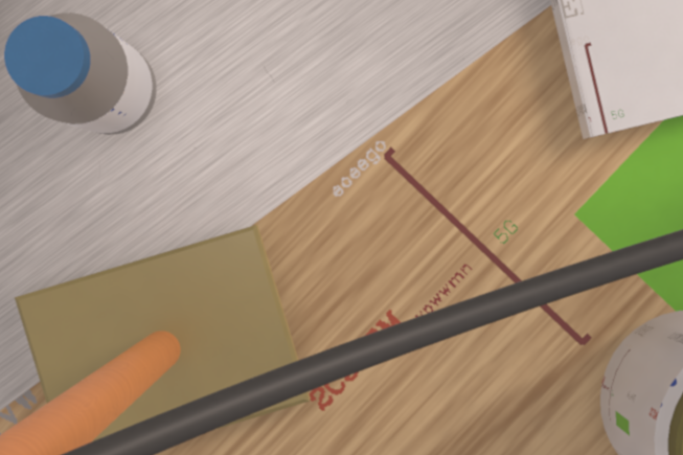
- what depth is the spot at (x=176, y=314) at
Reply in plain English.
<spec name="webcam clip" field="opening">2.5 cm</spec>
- The z-distance from the camera to the spot at (x=176, y=314) is 59 cm.
